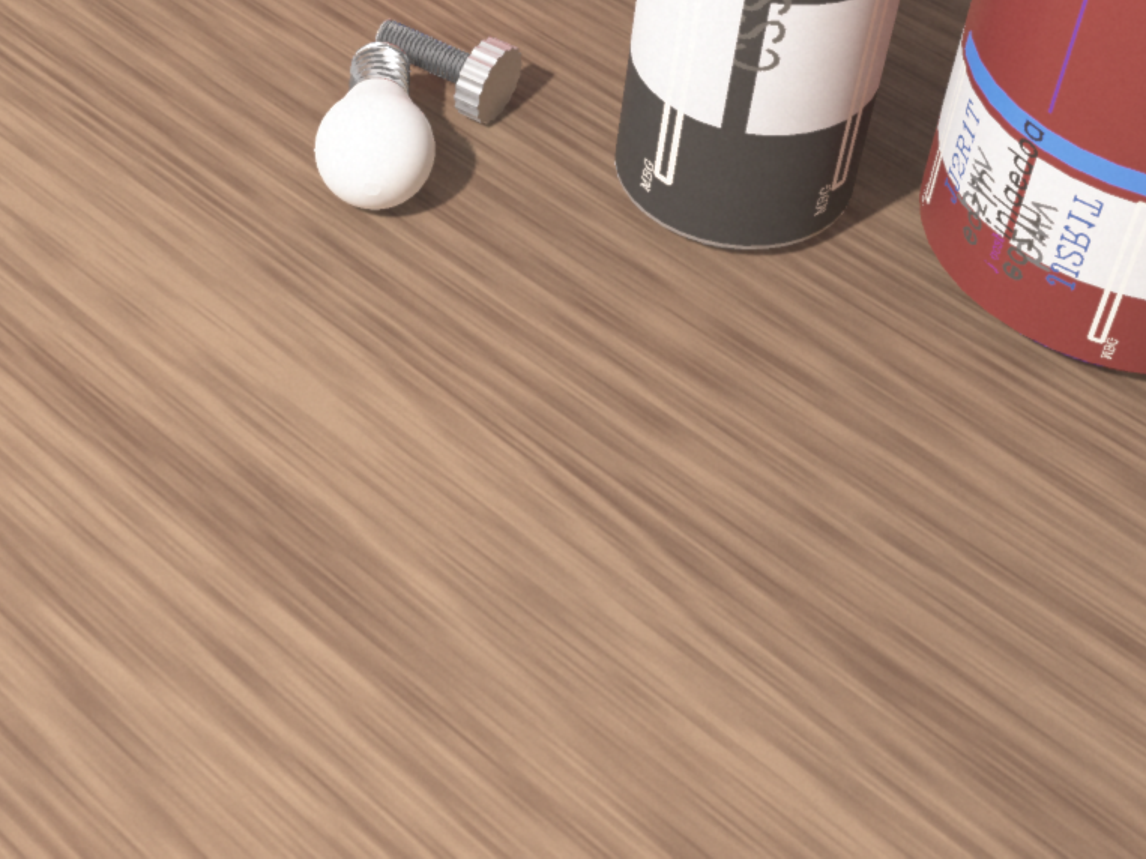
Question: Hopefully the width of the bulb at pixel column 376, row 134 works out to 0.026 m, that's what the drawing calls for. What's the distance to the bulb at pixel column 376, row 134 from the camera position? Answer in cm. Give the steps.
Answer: True size ≈ 2.4 cm
Edges: (334, 106), (433, 153)
Size in pixels = √((433 - 334)² + (153 - 106)²) = 110 px
Focal length ≈ 2190 px
Distance from the camera = focal length × true size / size in pixels = 2190 × 2.4 / 110 = 47.8 cm
